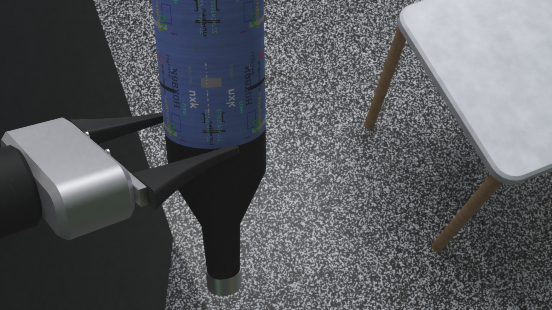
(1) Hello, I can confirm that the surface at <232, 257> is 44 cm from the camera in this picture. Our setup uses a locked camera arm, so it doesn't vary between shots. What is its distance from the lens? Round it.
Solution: 44 cm
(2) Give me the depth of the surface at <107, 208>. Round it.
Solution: 32 cm
